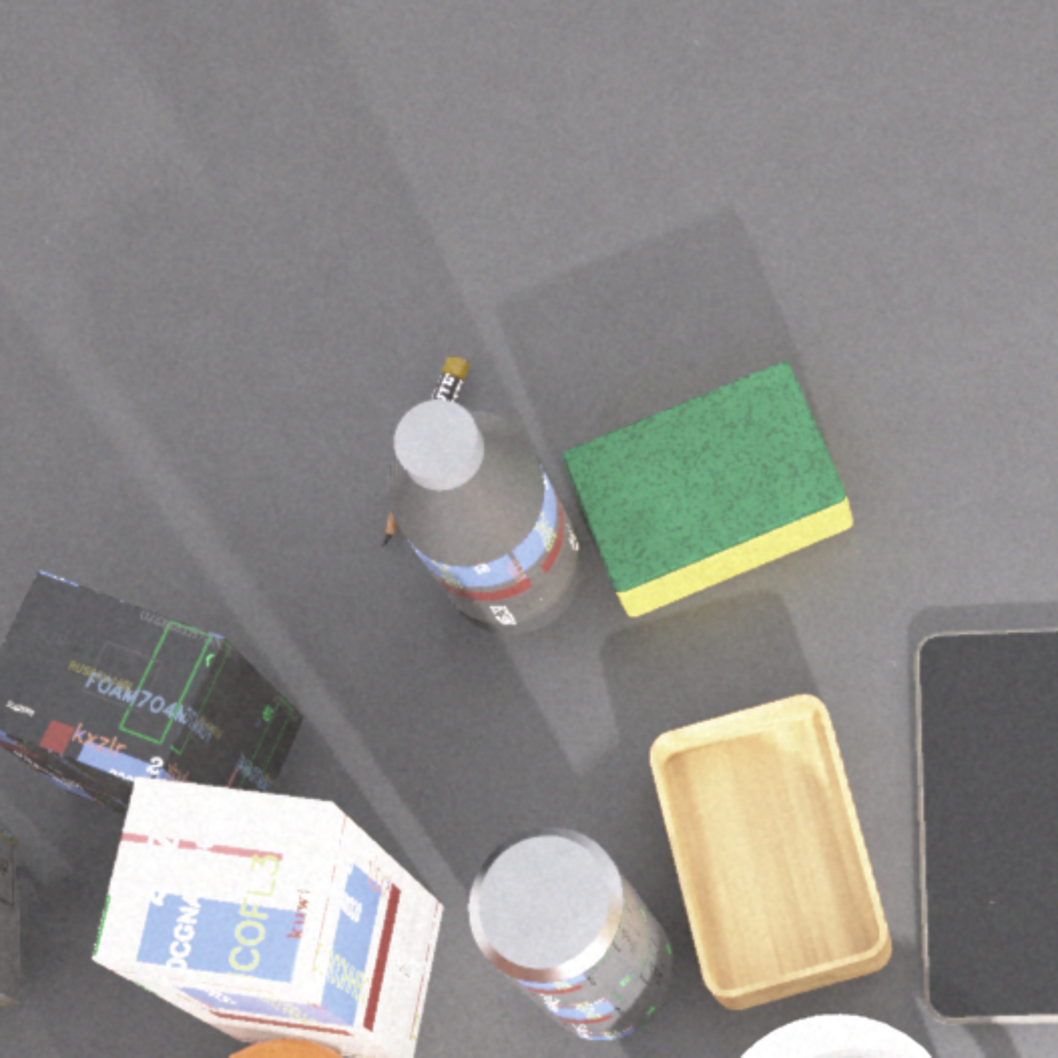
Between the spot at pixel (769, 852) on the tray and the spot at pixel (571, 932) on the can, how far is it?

Somewhere around 15.1 cm.

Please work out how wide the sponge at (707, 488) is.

Around 9.7 cm across.

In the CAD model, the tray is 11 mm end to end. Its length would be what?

11 mm can't be right. It looks like about 11.3 cm.

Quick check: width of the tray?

Around 7.2 cm across.

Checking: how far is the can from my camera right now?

Around 95.4 cm.

